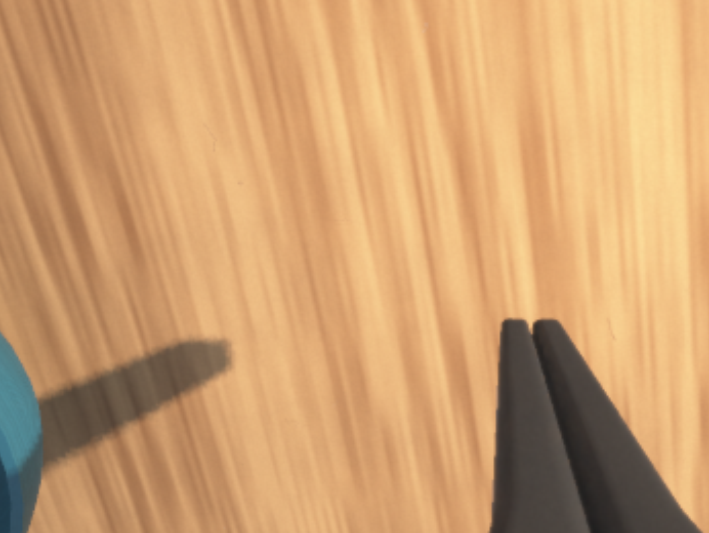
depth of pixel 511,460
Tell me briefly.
Depth: 9.2 centimeters.

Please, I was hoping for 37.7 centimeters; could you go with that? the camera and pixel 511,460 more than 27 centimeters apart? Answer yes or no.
no

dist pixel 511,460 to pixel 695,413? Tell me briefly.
The distance is about 14.1 centimeters.

